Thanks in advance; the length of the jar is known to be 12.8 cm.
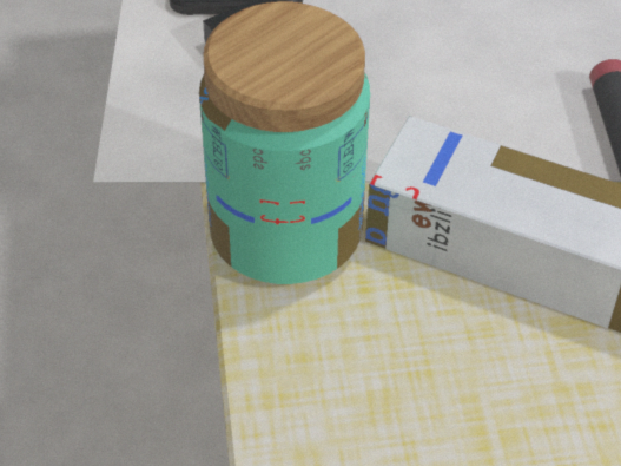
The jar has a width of 7 cm.
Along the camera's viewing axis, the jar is 49.7 cm out.
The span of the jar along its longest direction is 12.8 cm.
